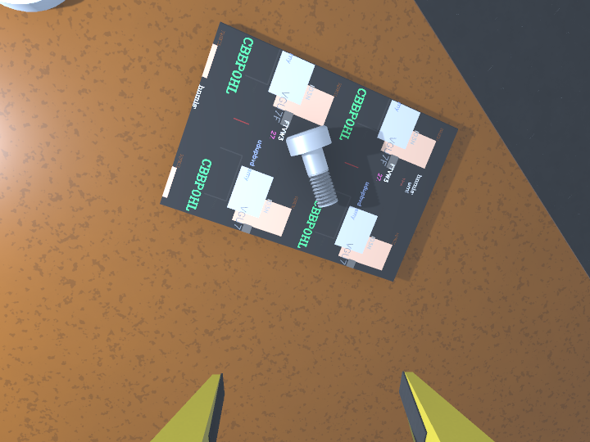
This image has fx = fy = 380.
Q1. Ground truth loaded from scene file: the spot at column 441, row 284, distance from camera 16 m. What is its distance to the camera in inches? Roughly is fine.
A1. I think there's been a mix-up: it looks like 16 inches, not 16 m.

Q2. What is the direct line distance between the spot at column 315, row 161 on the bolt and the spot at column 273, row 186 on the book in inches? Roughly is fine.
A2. 2 inches

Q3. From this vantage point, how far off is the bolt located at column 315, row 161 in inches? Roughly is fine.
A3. 13 inches

